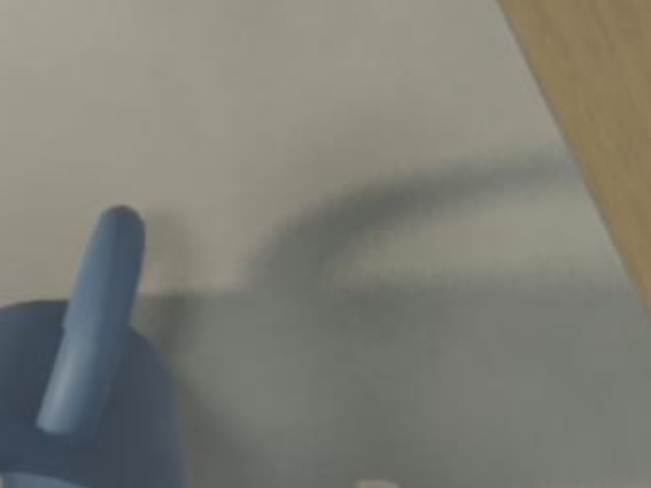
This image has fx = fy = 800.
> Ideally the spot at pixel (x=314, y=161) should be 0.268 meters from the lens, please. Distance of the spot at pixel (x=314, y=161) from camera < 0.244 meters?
yes
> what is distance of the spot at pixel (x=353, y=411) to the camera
~0.229 meters
